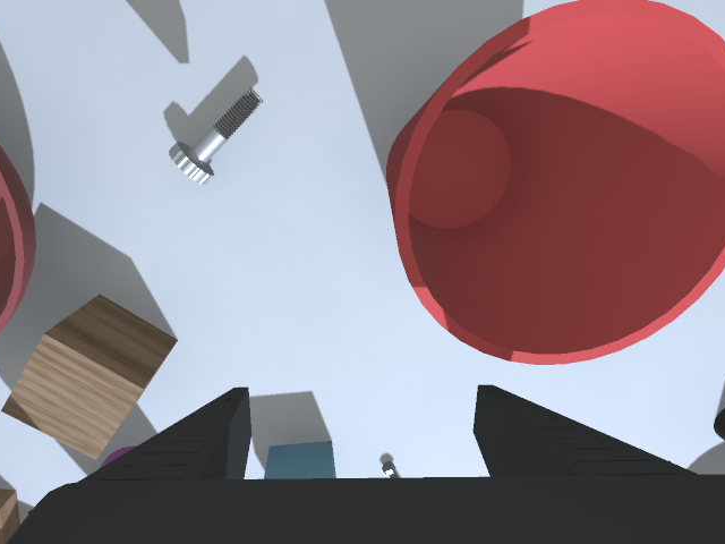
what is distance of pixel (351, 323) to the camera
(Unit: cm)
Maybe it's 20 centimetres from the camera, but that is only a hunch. 20.8 centimetres
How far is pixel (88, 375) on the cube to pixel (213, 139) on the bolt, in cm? 10.6 centimetres
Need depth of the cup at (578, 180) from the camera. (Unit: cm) 15 centimetres
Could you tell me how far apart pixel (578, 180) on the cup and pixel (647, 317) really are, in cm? 5.7 centimetres
